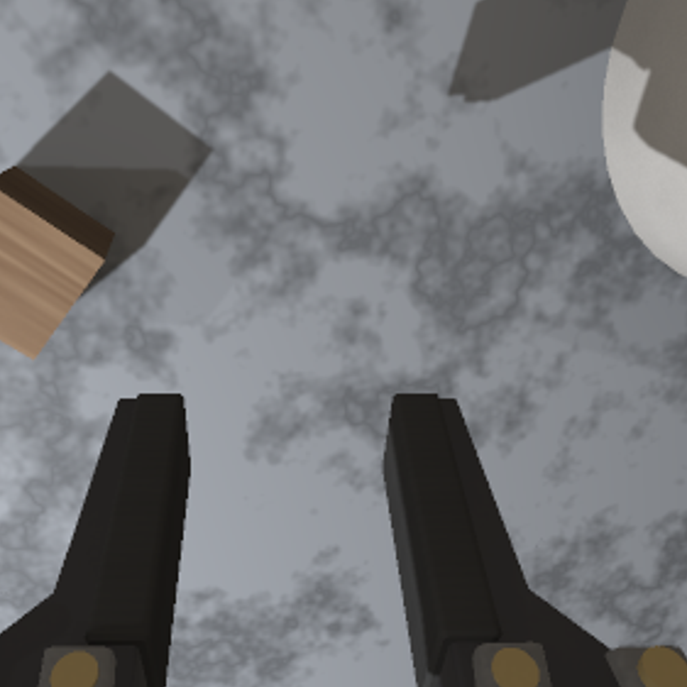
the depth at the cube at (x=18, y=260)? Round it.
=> 14 cm, roughly.
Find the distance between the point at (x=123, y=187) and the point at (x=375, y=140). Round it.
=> About 6 cm, straight-line.
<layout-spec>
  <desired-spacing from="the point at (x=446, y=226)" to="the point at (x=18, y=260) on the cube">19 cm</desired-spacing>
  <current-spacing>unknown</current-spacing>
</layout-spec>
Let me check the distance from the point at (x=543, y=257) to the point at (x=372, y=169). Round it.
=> Somewhere around 5 cm.
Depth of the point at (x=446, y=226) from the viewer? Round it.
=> That's 18 cm.
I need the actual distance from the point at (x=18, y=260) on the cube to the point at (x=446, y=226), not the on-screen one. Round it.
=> Somewhere around 10 cm.
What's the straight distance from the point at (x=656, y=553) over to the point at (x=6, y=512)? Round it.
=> Approximately 20 cm.
